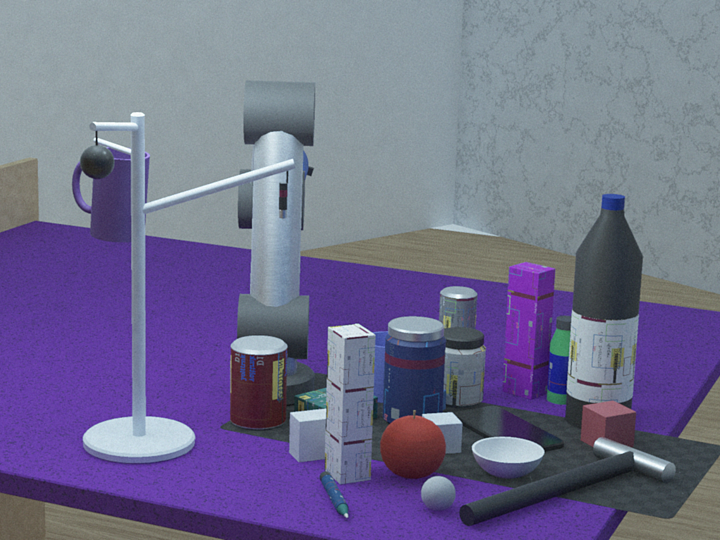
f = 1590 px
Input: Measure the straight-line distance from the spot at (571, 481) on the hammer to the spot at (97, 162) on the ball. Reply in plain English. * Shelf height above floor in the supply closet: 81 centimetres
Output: It comes to 67 centimetres.
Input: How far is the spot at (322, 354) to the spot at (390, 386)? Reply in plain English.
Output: Looks like 33 centimetres.
